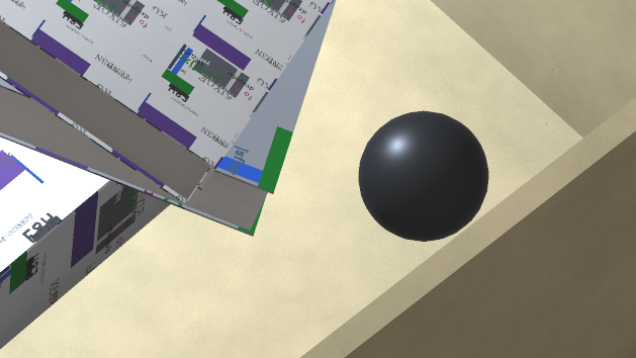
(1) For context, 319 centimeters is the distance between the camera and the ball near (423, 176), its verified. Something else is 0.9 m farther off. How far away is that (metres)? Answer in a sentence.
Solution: Going by the figure you gave, it's 4.09 m.
